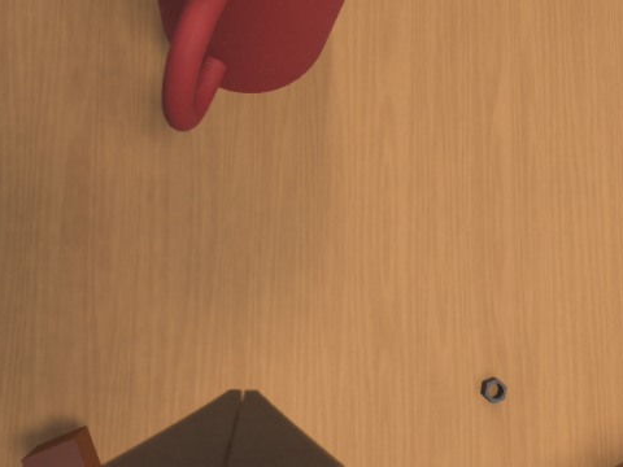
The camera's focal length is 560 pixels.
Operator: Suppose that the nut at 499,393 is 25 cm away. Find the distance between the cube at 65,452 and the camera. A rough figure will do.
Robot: 20 cm
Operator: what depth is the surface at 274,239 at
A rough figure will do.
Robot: 24 cm
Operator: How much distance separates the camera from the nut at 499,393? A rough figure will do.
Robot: 25 cm
